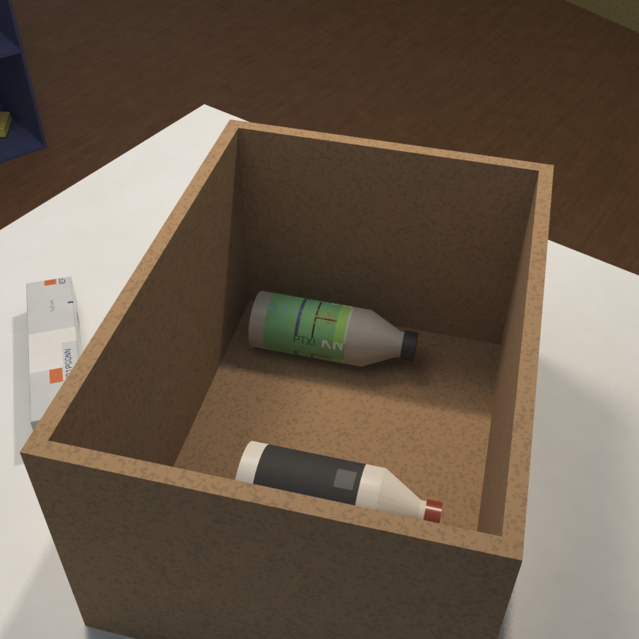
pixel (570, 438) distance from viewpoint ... 0.801 metres
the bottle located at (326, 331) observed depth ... 0.829 metres
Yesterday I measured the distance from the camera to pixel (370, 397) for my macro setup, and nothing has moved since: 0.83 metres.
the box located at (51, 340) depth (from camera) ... 0.833 metres
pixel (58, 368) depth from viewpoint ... 0.807 metres
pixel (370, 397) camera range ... 0.83 metres
